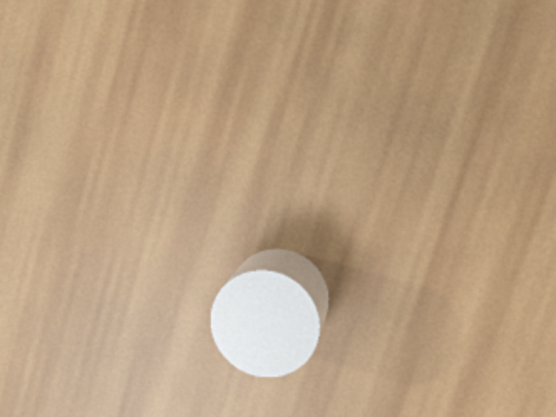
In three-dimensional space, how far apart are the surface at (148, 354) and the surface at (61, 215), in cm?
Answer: 4.4 cm
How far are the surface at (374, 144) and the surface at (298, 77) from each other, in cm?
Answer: 2.5 cm
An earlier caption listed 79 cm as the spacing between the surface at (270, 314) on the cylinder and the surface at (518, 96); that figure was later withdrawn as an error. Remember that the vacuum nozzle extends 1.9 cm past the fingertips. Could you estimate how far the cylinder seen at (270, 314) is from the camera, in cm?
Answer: 21.2 cm
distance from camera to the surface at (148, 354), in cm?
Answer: 24.4 cm
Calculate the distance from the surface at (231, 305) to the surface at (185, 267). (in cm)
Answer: 3 cm
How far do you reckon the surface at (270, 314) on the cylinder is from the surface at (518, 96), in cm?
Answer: 7.7 cm
